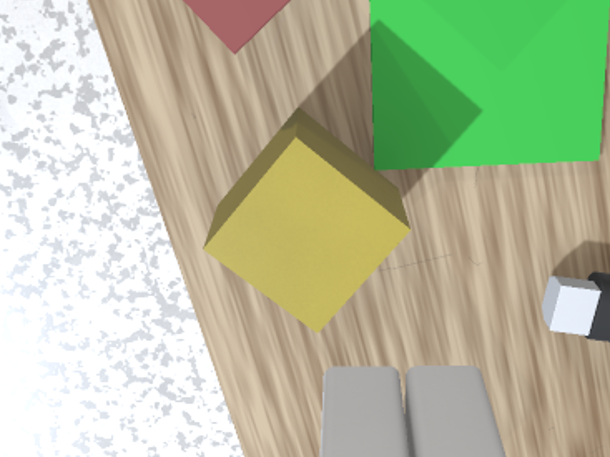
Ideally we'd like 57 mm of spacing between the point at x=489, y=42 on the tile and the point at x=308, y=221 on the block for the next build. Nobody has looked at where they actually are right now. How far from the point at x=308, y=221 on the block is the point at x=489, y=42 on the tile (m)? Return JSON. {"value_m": 0.08}
